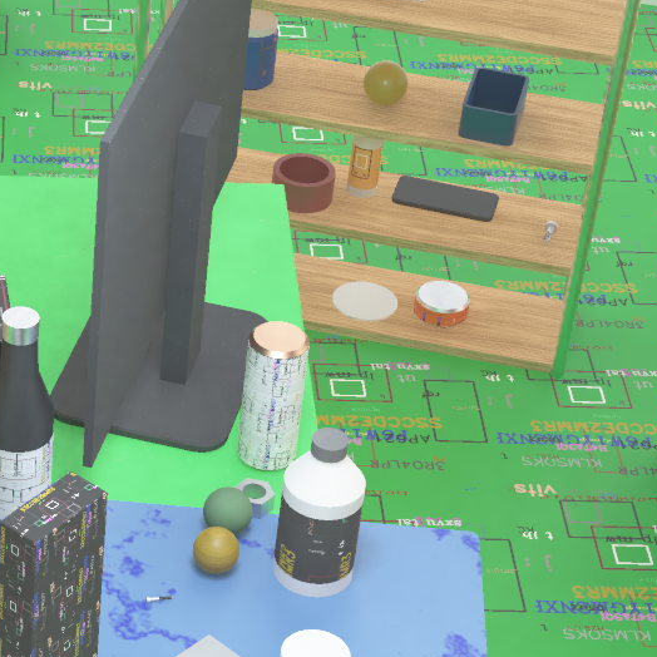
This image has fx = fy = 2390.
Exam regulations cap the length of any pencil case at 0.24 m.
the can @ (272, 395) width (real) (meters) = 0.05
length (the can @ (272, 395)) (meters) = 0.14
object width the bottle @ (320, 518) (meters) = 0.07
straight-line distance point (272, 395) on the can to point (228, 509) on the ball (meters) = 0.11
